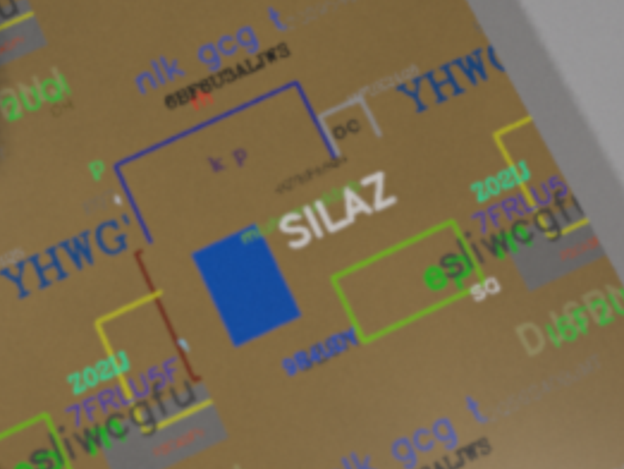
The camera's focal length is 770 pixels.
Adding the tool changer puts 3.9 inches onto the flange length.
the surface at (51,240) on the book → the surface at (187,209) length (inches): 0.8
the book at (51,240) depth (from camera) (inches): 4.5
